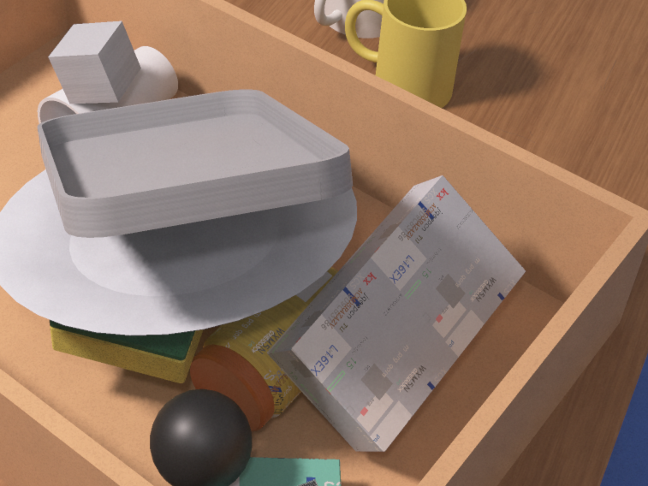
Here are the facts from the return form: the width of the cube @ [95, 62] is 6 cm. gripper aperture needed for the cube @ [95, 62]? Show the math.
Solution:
Physical size = 6.0 cm (from the question)
So the width is 6.0 cm.
